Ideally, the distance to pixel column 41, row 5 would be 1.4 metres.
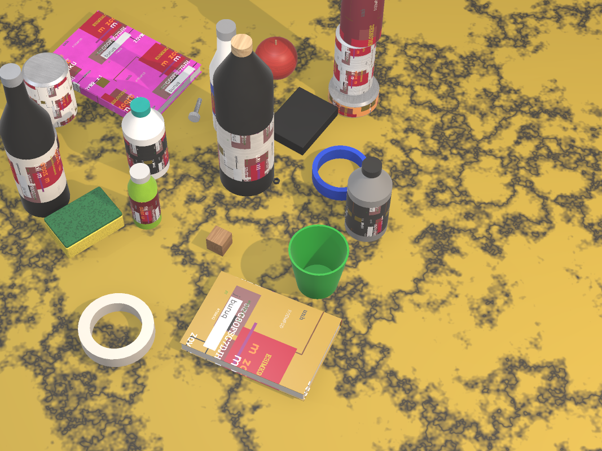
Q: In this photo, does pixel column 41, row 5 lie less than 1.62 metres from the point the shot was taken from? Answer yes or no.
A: no
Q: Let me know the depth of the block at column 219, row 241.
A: about 1.8 metres
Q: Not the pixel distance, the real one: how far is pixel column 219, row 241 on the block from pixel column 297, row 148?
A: about 0.23 metres
